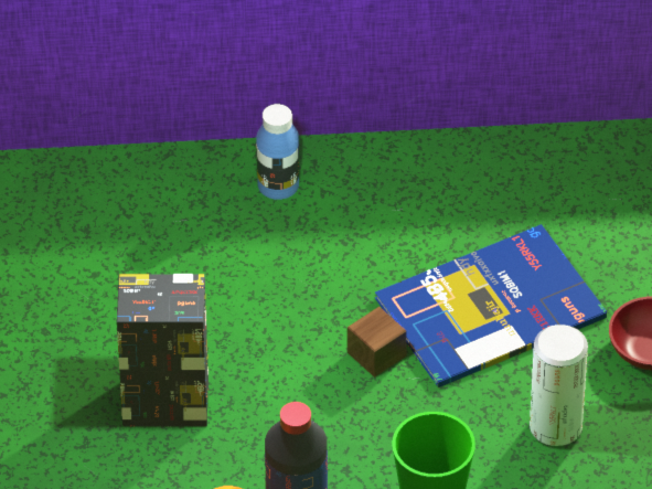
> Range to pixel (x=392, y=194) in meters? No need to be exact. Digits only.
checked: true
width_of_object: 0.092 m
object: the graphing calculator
4.5
